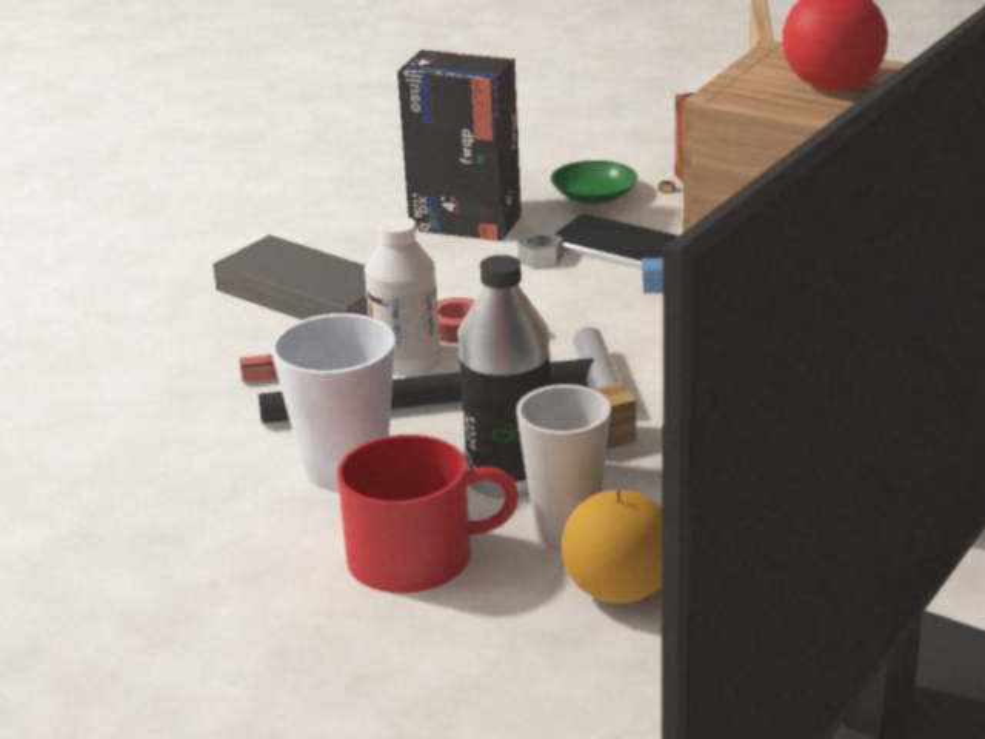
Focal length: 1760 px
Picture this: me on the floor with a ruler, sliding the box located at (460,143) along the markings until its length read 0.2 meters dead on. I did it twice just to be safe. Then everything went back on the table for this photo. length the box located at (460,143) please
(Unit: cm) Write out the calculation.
Real span = 20.0 cm (as stated)
There's nothing to calculate: the length is 20.0 cm.
